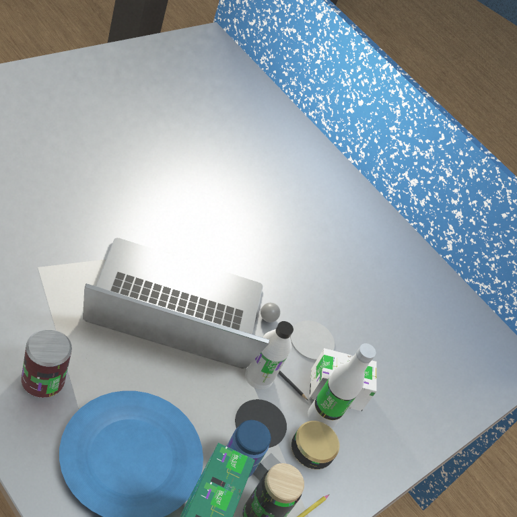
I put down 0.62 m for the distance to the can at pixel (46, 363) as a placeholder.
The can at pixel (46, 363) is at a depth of 1.35 m.
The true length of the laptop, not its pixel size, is 0.32 m.
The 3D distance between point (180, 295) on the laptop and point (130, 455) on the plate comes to 0.36 m.
